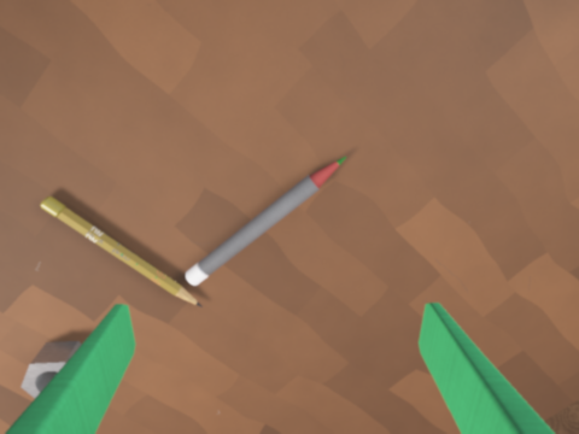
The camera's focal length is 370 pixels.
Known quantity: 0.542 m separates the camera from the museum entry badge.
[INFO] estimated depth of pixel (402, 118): 0.177 m
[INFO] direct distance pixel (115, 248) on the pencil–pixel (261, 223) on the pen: 0.075 m
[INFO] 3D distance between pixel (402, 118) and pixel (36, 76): 0.165 m
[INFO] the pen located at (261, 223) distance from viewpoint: 0.182 m
